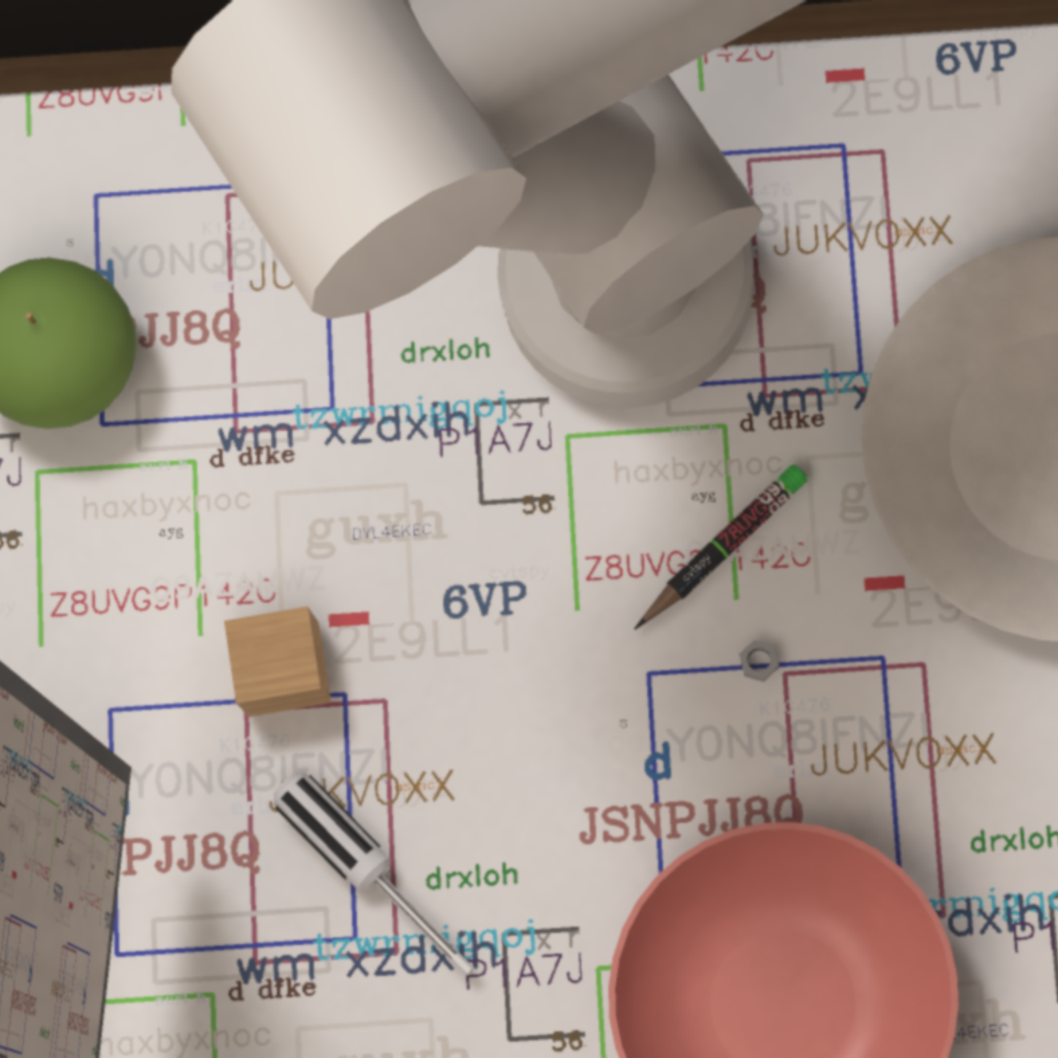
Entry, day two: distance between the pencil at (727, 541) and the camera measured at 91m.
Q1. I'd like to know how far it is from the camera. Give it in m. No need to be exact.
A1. That 91m doesn't fit this picture. I'd estimate 1.6m.

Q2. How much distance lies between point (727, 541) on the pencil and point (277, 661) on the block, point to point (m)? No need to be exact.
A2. 0.2m

